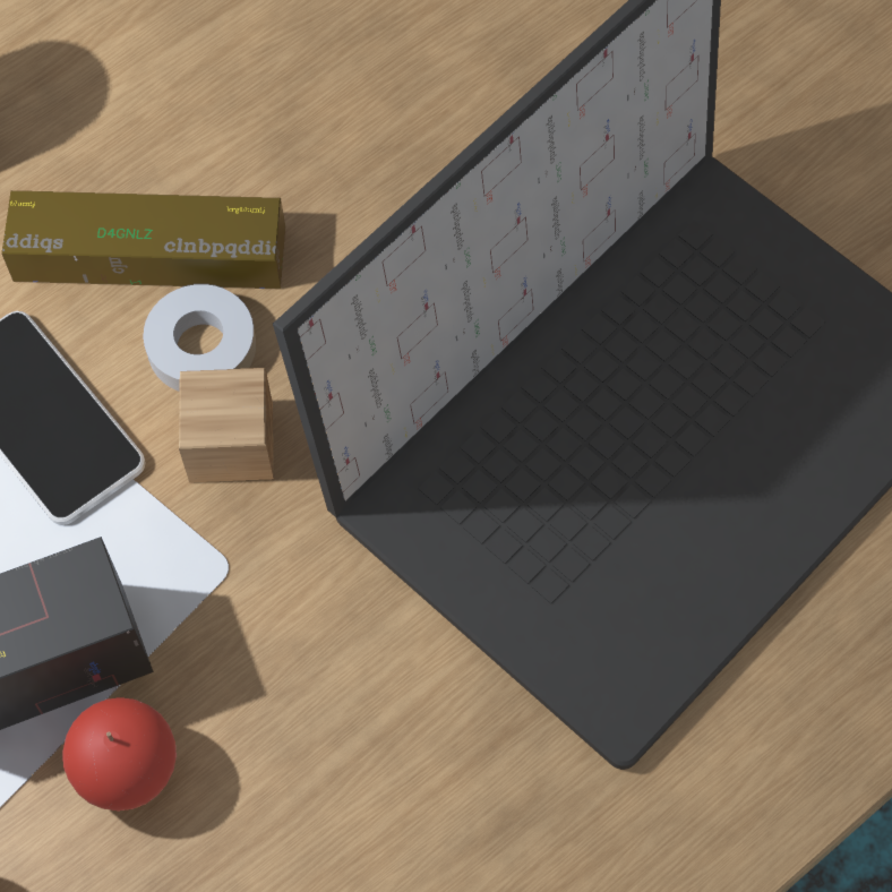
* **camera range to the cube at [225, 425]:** 1252 mm
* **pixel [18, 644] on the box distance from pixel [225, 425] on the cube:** 186 mm
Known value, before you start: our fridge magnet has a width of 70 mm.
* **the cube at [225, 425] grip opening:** 56 mm
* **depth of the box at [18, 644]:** 1164 mm
